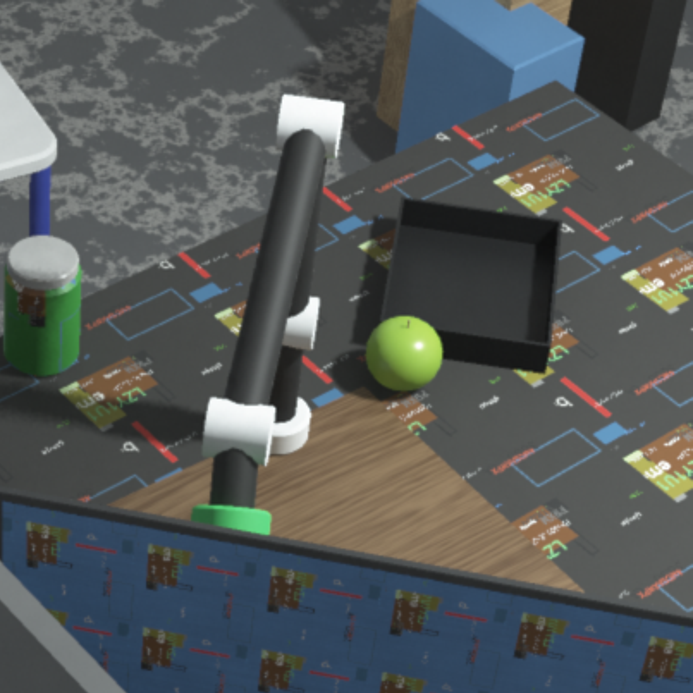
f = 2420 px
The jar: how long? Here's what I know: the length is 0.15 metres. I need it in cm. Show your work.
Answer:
Real span = 15.0 cm (your figure)
No estimate is needed, so the answer is 15.0 cm.
